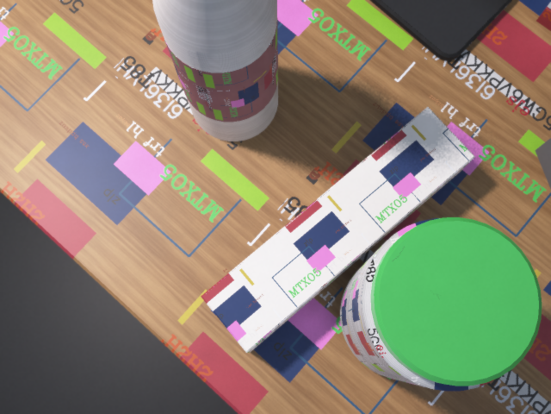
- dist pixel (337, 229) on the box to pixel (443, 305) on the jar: 4.8in.
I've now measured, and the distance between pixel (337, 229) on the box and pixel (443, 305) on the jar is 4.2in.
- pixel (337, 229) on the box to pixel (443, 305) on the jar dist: 4.2in.
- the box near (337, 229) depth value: 13.9in.
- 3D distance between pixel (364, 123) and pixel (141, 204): 5.5in.
